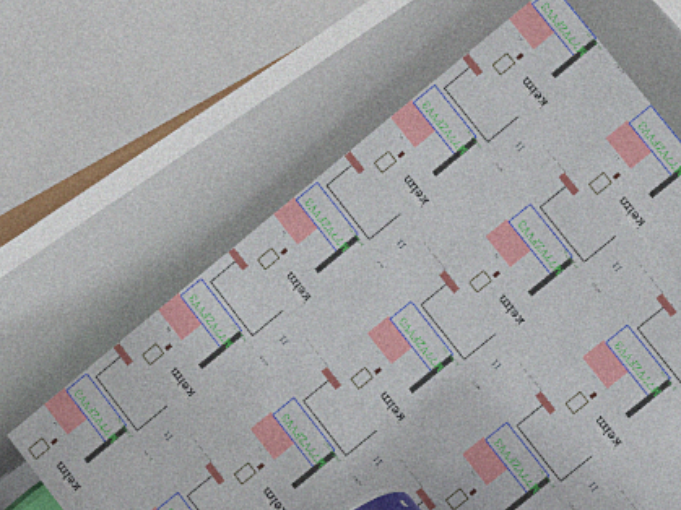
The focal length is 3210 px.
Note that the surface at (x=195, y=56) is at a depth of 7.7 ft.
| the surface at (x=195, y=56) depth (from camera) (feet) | 7.7 |
